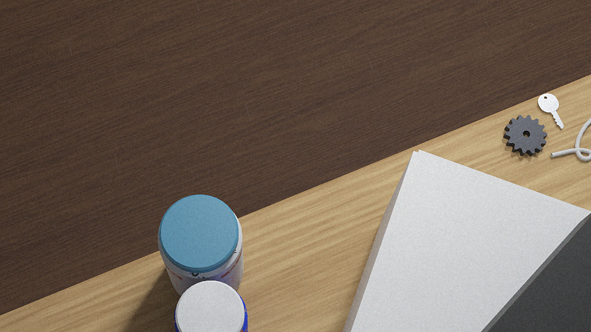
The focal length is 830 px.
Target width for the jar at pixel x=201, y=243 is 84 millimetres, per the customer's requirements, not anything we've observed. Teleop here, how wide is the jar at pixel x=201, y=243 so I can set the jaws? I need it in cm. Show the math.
Distance from the camera ≈ 78.7 cm
Endpoints: (158, 248), (242, 239)
Size in the image = √((242 - 158)² + (248 - 239)²) = 84 px
True size = distance from the camera × size in the image / focal length = 78.7 × 84 / 830 = 8.0 cm
